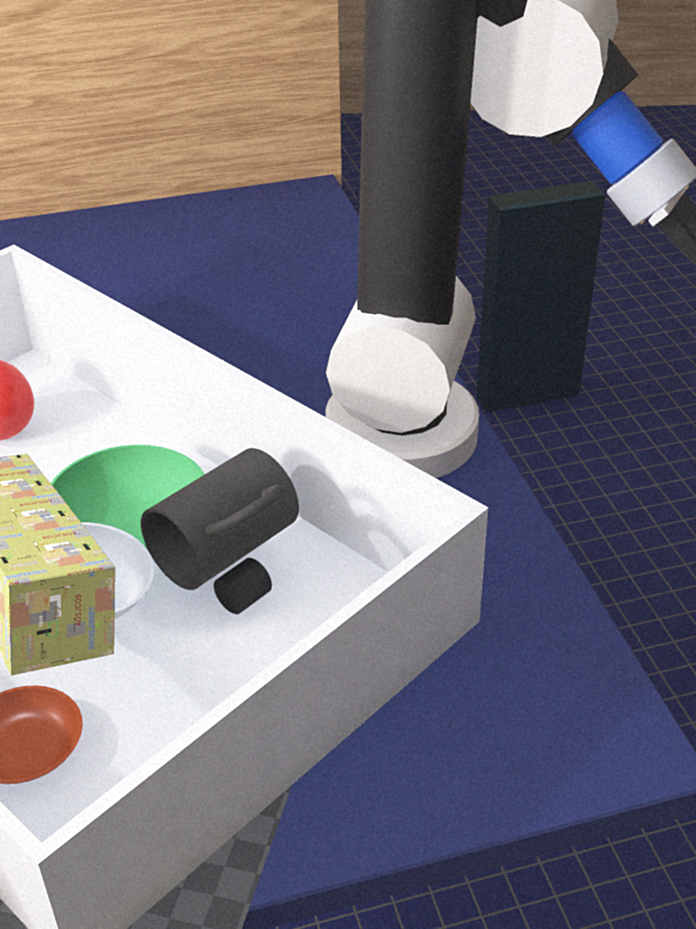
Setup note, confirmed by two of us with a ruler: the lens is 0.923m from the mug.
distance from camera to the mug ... 0.923m
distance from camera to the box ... 0.749m
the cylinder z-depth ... 0.947m
